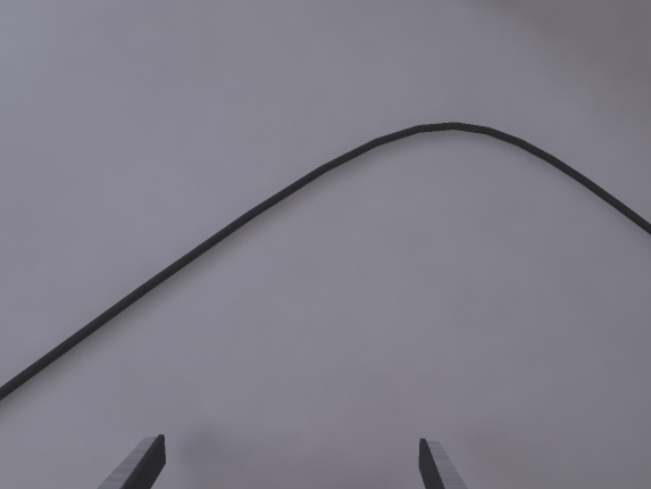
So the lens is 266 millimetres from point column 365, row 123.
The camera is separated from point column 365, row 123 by 266 millimetres.
